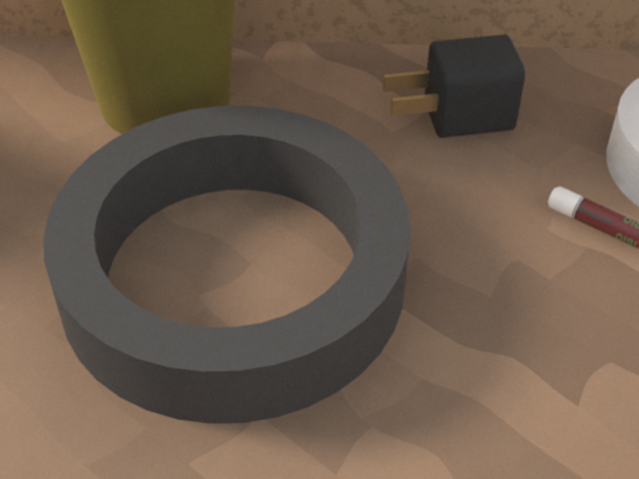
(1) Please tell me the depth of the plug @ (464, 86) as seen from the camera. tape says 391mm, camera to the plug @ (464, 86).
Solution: 391mm
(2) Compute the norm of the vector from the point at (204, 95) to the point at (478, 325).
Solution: approx. 140mm
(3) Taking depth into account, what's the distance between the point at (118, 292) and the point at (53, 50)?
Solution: approx. 172mm
